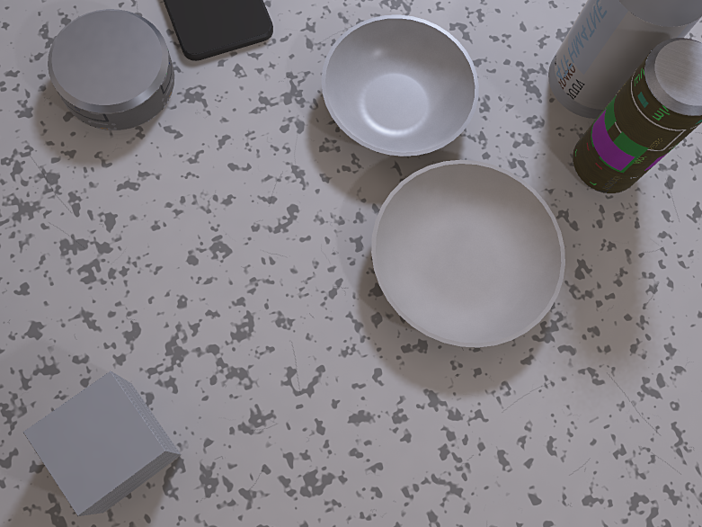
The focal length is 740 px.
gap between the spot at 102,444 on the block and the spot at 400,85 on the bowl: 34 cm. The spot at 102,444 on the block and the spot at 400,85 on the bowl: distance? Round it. I get 34 cm.
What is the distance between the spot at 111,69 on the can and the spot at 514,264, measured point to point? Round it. I get 32 cm.
